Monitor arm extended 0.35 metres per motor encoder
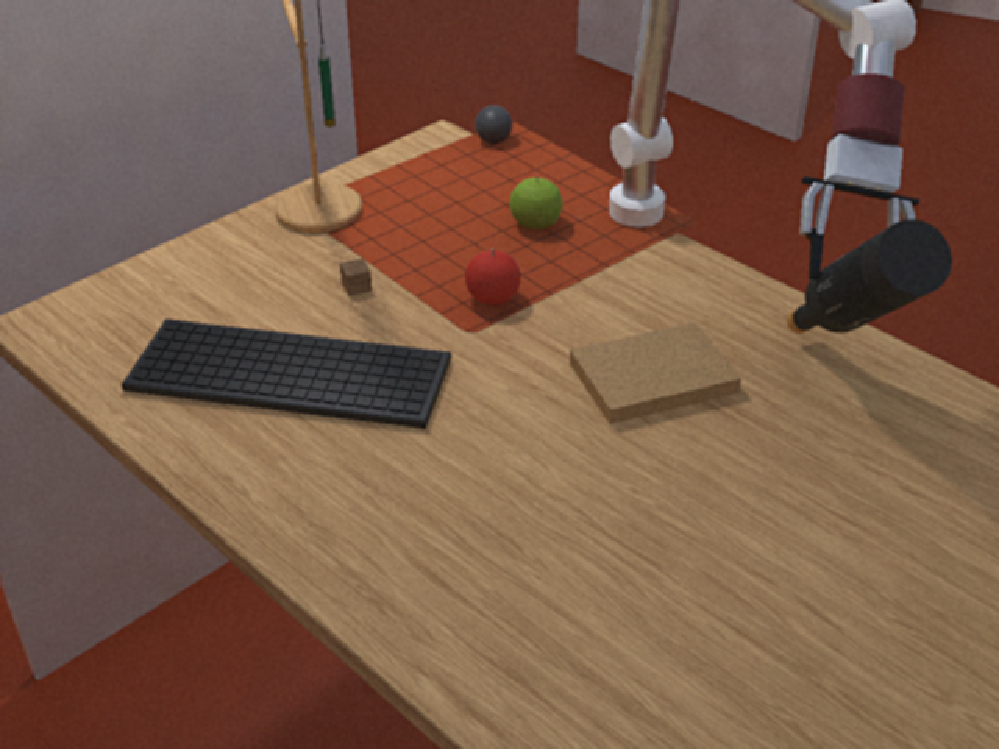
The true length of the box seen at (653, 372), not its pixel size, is 0.17 metres.
